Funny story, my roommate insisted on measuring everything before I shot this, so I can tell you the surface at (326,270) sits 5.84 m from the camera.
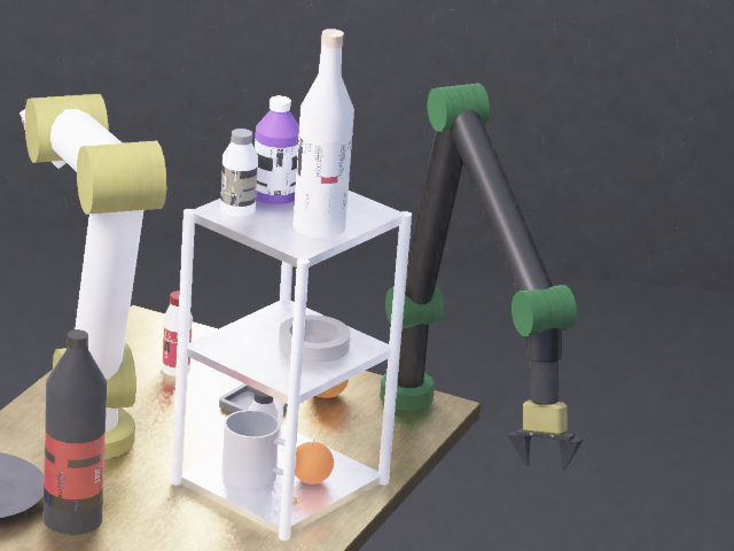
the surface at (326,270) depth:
5.84 m
